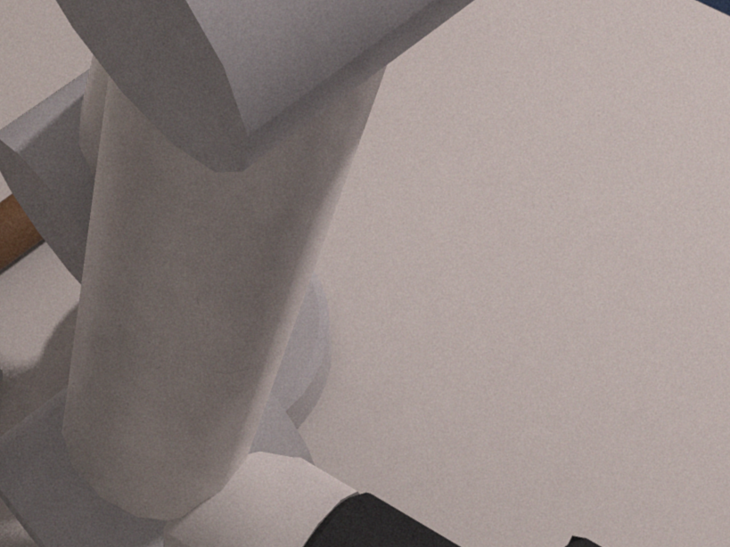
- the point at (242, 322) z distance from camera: 39.5 cm
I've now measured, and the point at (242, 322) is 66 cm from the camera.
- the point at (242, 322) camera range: 66 cm
